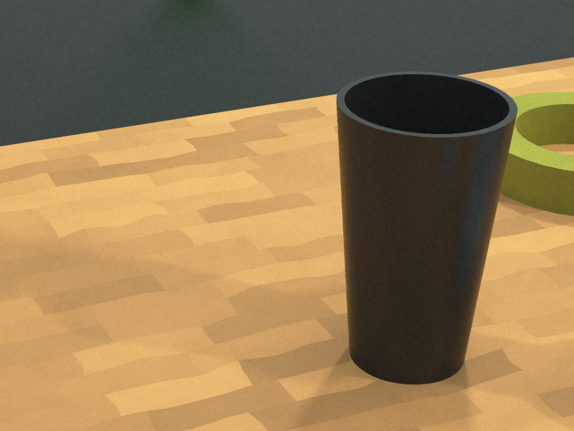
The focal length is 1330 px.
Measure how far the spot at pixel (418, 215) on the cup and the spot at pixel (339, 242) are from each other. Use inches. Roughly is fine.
About 6 inches
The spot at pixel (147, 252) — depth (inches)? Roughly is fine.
About 24 inches
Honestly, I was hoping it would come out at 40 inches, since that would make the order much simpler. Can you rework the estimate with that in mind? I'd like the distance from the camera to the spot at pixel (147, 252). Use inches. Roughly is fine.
About 24 inches
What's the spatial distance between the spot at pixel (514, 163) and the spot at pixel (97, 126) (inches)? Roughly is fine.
About 81 inches
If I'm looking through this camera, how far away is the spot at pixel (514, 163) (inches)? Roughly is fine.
About 26 inches
